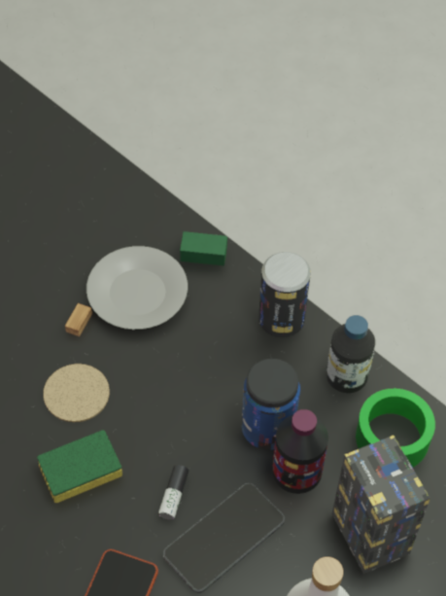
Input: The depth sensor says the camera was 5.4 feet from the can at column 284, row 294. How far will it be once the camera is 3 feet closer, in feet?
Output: 2.4 feet
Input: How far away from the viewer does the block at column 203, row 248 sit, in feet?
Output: 5.9 feet
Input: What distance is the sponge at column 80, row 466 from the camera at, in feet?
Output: 5.2 feet
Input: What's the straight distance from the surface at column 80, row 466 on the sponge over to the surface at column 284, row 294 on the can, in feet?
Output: 1.2 feet
